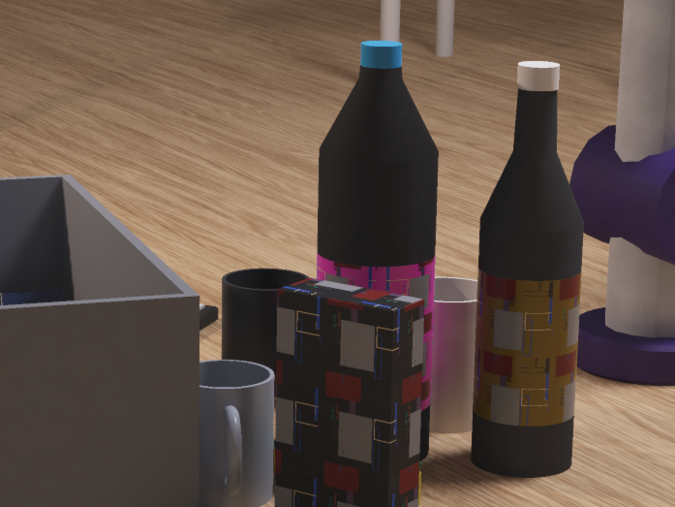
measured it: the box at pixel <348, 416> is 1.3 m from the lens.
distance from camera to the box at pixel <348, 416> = 1.3 m
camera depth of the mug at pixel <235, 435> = 1.34 m
